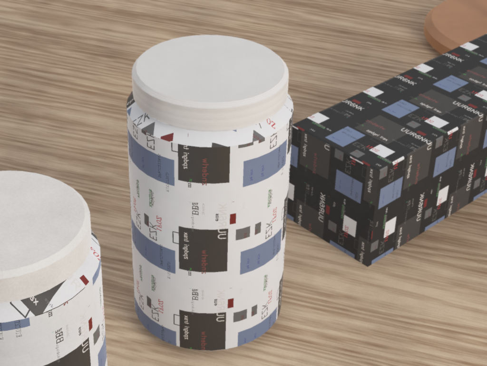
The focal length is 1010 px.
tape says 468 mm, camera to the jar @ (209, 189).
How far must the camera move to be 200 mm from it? 268 mm.
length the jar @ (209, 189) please About 161 mm.
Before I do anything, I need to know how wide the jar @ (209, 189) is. About 78 mm.
